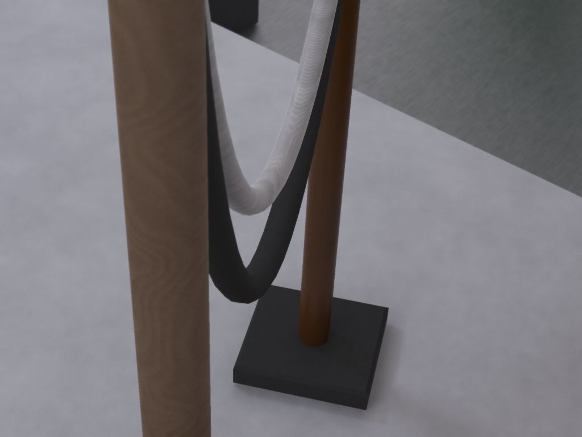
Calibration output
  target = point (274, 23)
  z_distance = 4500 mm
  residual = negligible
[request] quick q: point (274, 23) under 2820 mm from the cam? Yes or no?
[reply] No
